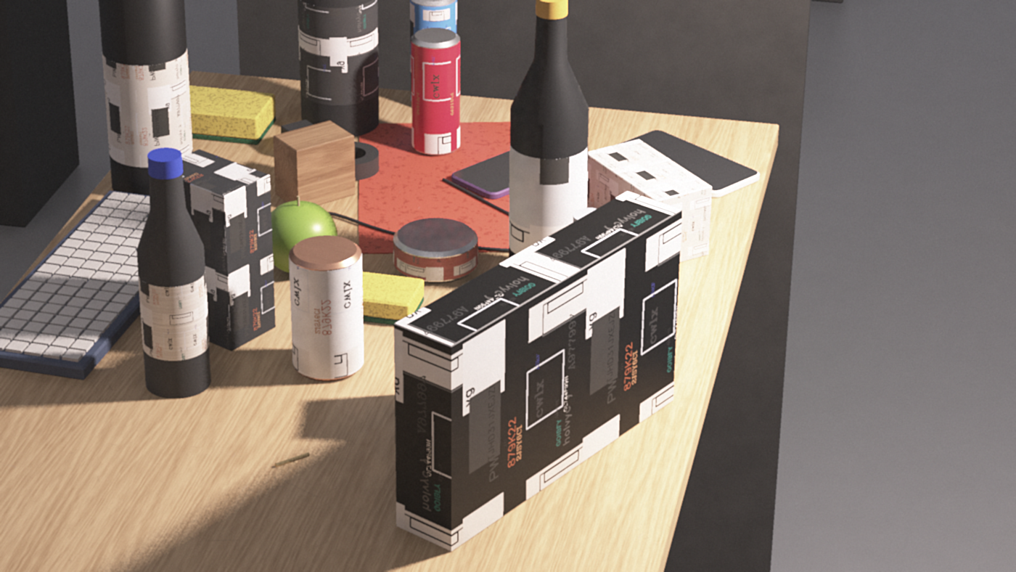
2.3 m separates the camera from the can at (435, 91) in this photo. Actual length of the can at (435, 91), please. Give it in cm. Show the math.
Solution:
Distance = 230.0 cm (as stated)
Edge pixels: (435, 27), (435, 156)
Apparent size = 156 - 27 = 129 px
Focal length ~ 2470 px
True size = distance * apparent size / focal length = 230.0 * 129 / 2470 = 12.0 cm
